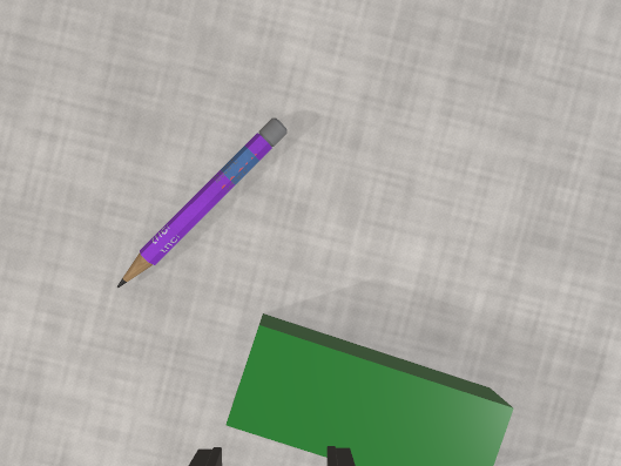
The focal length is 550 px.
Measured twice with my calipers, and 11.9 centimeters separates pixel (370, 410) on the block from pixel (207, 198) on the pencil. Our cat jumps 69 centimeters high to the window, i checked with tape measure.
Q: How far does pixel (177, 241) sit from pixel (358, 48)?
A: 12.5 centimeters
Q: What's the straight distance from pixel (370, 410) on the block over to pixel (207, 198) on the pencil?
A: 11.9 centimeters
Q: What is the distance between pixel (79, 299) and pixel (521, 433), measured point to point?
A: 22.4 centimeters
